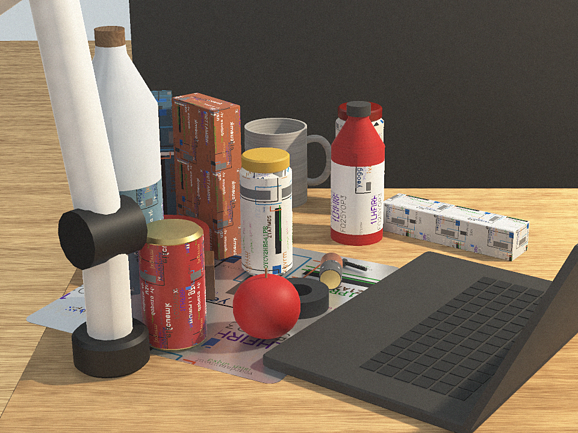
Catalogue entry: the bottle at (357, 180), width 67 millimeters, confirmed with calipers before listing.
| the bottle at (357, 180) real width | 67 millimeters |
